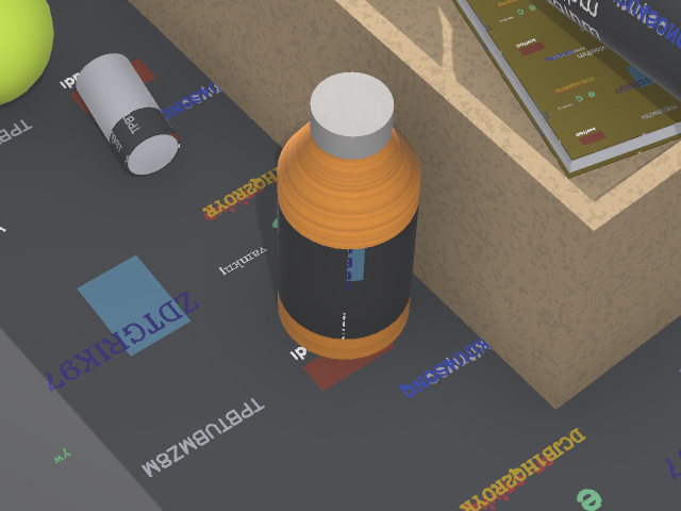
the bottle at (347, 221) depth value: 0.733 m
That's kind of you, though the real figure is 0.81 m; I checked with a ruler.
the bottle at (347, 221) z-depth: 0.81 m
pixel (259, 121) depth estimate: 0.965 m
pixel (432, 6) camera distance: 1.011 m
